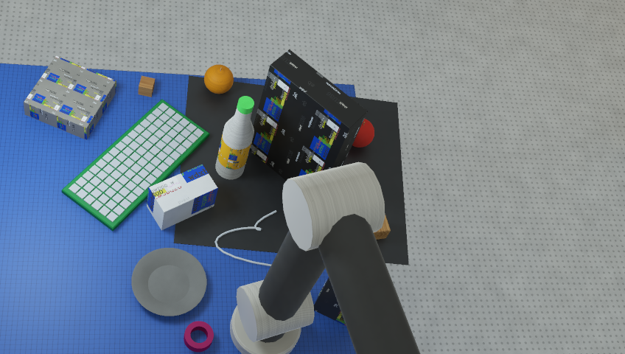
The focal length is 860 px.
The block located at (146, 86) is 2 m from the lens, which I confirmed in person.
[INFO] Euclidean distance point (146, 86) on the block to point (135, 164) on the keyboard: 0.21 m.
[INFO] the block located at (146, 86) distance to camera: 2 m.
